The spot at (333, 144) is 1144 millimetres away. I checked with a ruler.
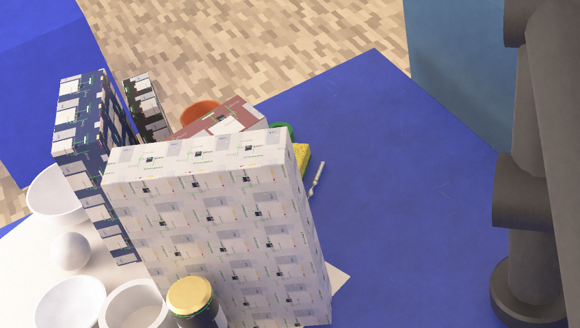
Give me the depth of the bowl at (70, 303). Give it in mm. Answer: around 1016 millimetres
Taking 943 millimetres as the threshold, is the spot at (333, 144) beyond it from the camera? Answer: yes
